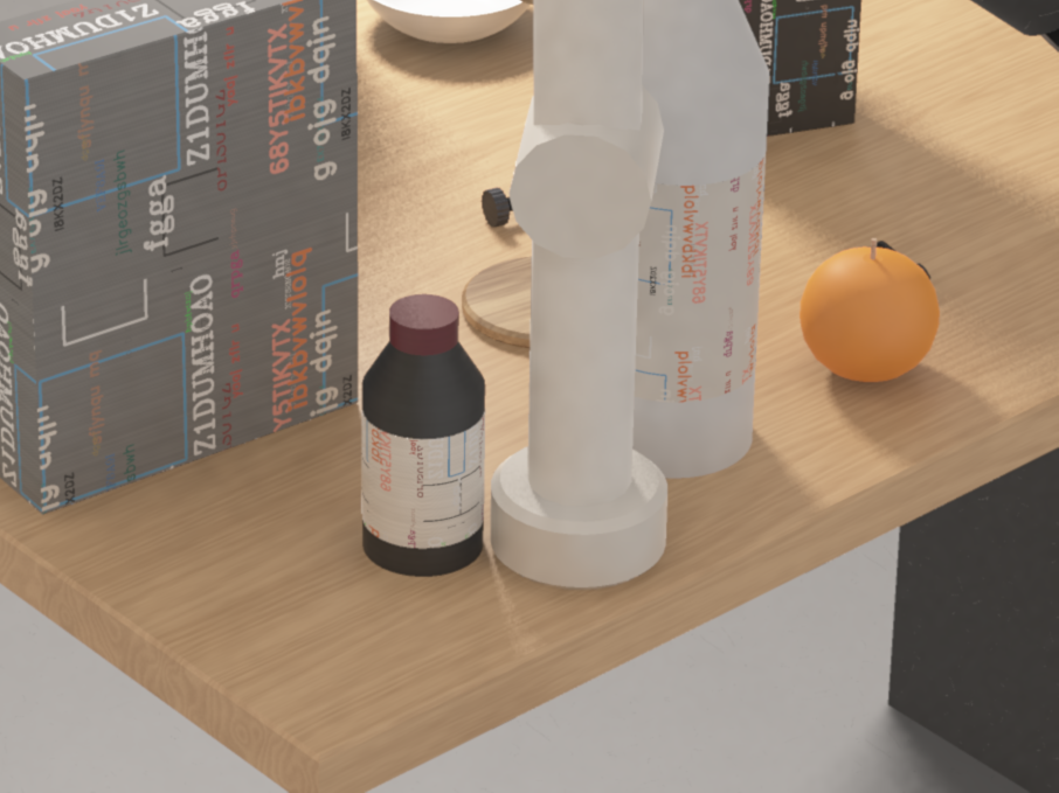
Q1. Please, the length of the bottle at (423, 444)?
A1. It comes to about 0.13 m.

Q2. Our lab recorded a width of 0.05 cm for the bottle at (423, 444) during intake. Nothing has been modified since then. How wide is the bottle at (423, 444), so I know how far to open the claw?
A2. Roughly 0.05 m. The 0.05 cm figure must have the wrong number or unit.

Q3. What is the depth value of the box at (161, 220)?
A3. 1.93 m or so.

